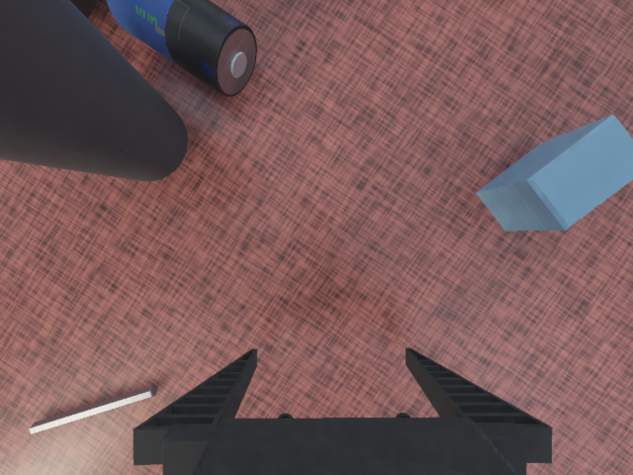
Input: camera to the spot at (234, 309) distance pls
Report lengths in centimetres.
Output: 14.2cm
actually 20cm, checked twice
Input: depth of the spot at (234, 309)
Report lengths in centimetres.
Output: 20cm
